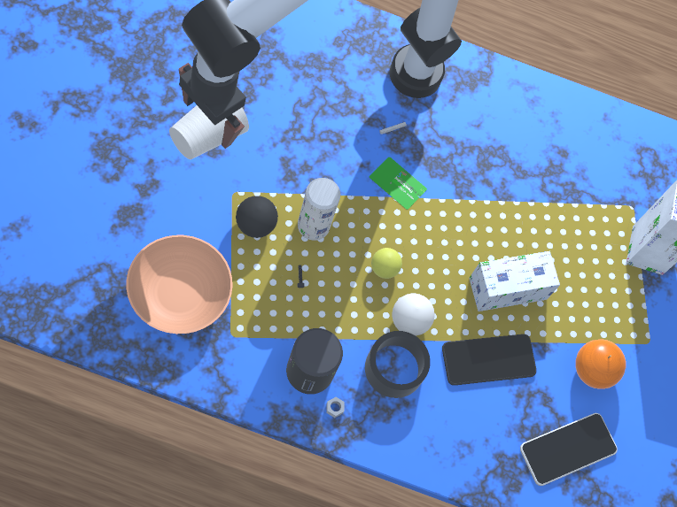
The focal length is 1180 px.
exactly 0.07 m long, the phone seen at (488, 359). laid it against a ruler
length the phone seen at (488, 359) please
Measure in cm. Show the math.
Physical size = 7.0 cm (from the question)
No estimate is needed, so the answer is 7.0 cm.
